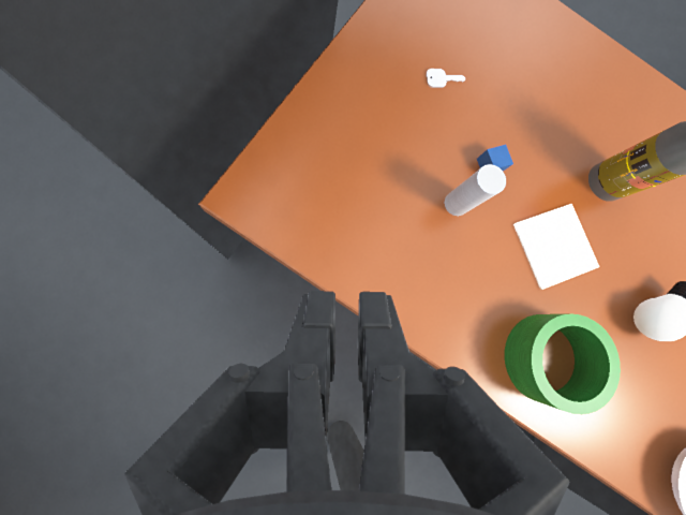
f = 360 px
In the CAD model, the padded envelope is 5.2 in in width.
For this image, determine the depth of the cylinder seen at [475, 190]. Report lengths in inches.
14.1 in from the camera.
